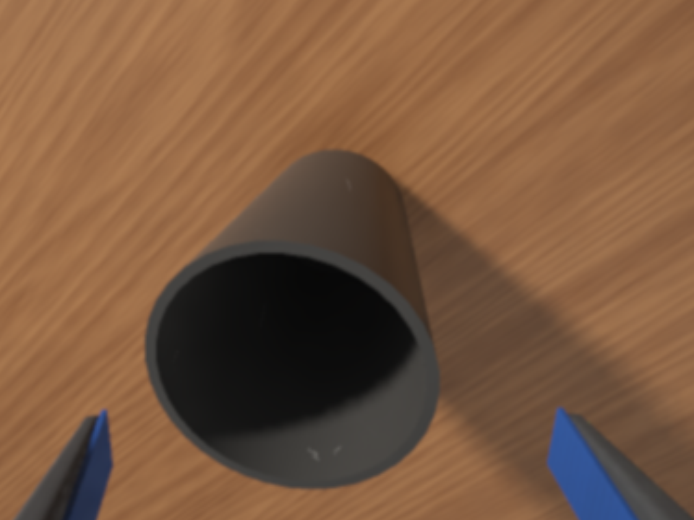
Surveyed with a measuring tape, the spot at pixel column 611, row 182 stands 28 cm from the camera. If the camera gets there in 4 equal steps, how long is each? It works out to 7 cm.
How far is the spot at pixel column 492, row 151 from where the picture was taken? Depth: 27.9 cm.
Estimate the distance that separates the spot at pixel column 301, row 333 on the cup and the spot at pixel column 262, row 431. It comes to 5.3 cm.
